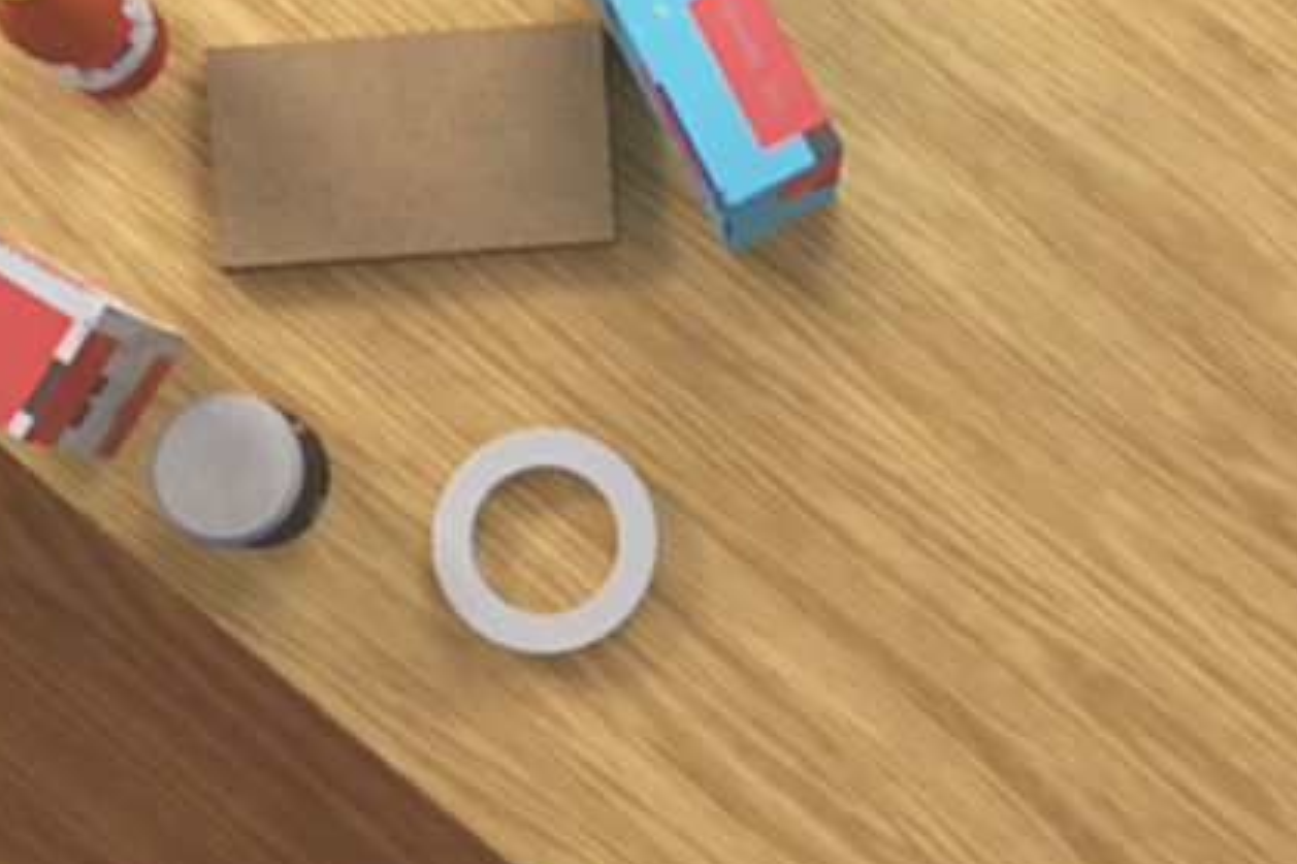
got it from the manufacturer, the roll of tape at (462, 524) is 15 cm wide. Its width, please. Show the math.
True span = 15.0 cm (from the question)
So the width is 15.0 cm.
